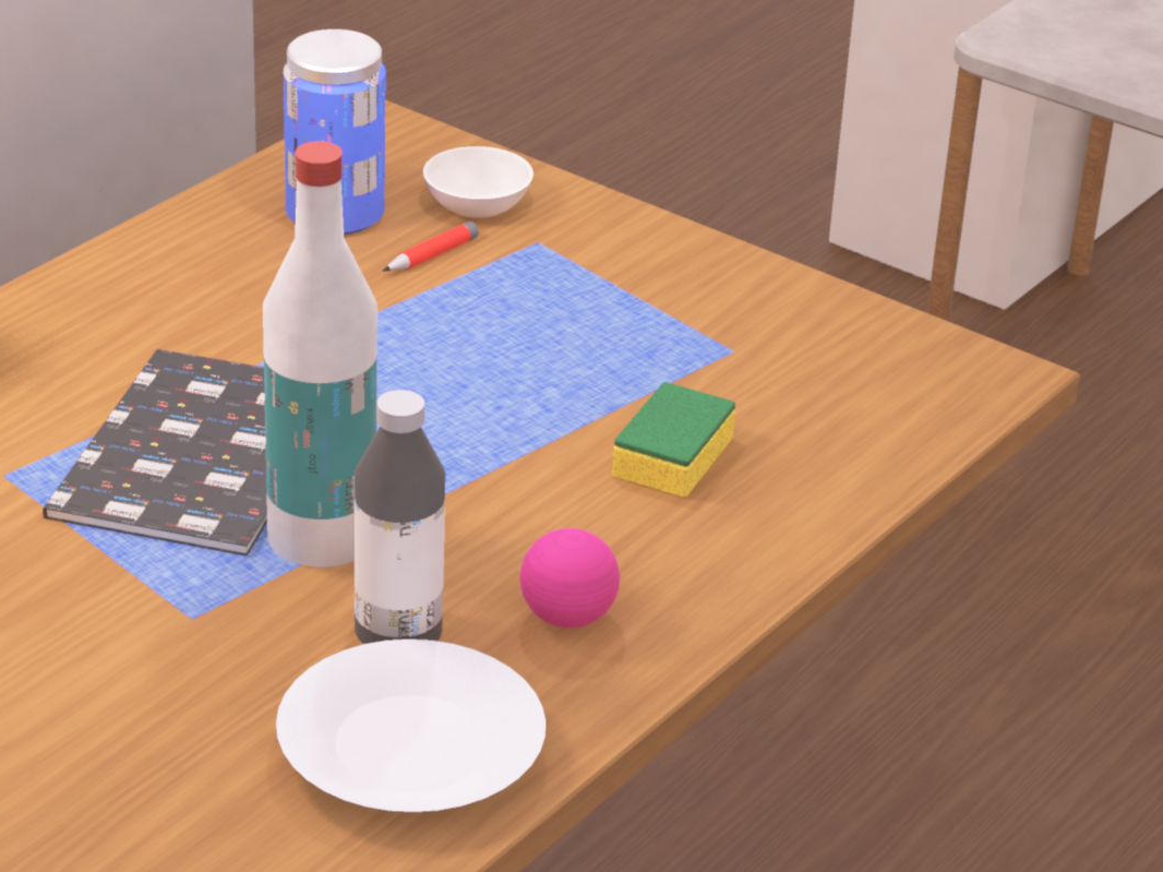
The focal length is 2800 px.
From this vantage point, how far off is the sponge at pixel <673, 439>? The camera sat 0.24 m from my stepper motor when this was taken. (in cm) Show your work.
Real size ≈ 7.1 cm
Opposite edges: (626, 425), (720, 452)
Apparent size = √((720 − 626)² + (452 − 425)²) = 98 px
Depth = focal length × real size / apparent size = 2800 × 7.1 / 98 = 202.9 cm
